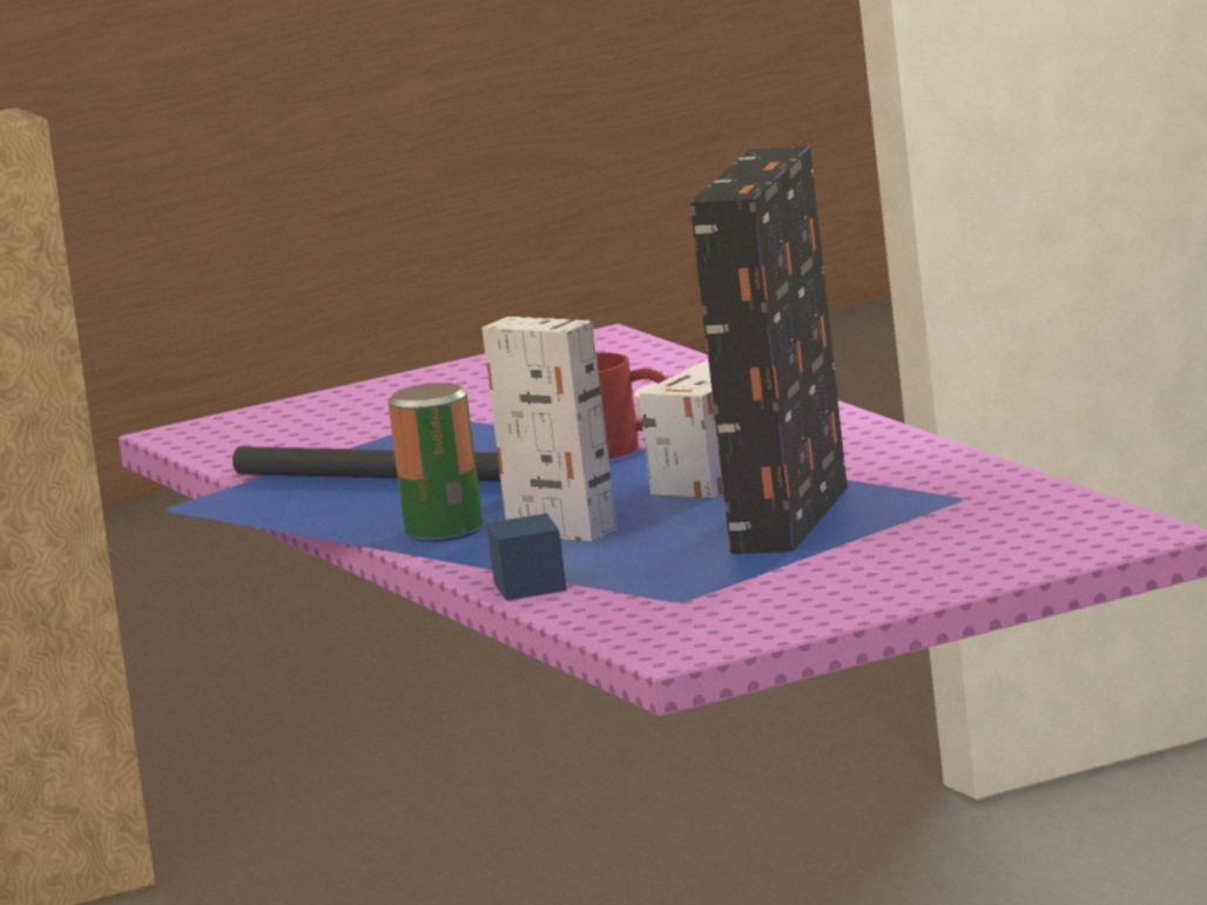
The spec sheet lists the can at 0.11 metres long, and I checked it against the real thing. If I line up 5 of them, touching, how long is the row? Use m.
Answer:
0.55 metres.
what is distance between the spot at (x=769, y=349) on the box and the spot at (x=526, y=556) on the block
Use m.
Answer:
0.22 metres.
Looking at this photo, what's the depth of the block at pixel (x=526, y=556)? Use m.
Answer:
4.3 metres.
